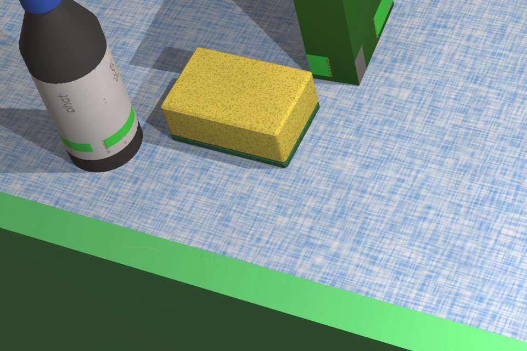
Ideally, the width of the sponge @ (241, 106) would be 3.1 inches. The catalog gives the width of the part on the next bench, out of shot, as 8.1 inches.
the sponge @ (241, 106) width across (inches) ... 2.8
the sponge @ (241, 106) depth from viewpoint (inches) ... 38.7
